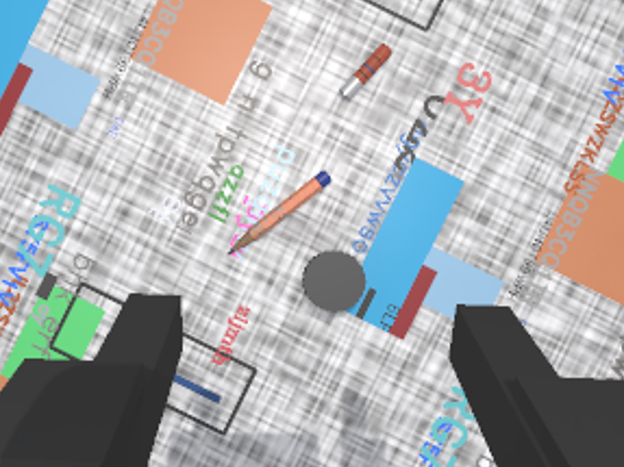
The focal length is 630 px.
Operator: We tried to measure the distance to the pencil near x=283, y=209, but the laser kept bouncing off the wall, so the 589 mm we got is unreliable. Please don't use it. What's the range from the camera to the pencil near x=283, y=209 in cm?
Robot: 43.4 centimetres.
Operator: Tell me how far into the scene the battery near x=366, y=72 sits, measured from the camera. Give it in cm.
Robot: 44 centimetres.
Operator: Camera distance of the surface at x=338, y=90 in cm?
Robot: 44.9 centimetres.
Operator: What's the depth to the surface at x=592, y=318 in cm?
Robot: 45.6 centimetres.
